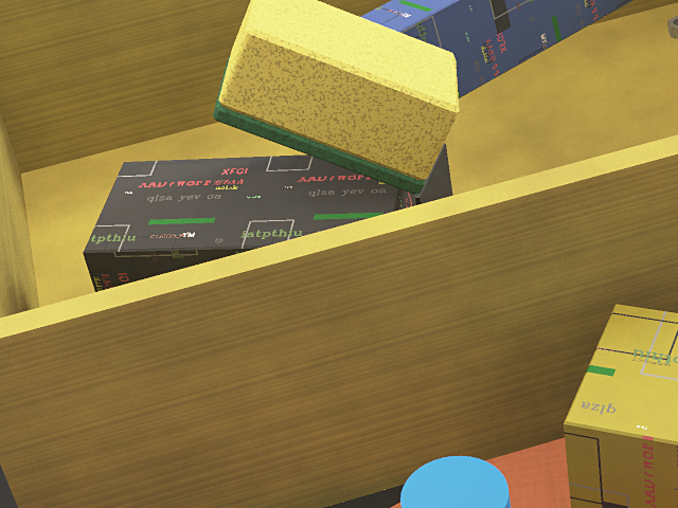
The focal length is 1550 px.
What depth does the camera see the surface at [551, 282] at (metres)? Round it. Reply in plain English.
The camera is separated from the surface at [551, 282] by 0.56 m.
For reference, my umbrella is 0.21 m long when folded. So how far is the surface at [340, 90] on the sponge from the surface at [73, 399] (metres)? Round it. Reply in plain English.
Measured point to point, the surface at [340, 90] on the sponge and the surface at [73, 399] are 0.15 m apart.
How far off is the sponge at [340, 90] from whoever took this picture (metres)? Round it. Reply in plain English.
The sponge at [340, 90] is at a depth of 0.59 m.
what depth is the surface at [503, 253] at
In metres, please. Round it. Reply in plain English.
The camera is separated from the surface at [503, 253] by 0.55 m.
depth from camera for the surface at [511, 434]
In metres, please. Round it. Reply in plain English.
The camera sees the surface at [511, 434] at a depth of 0.6 m.
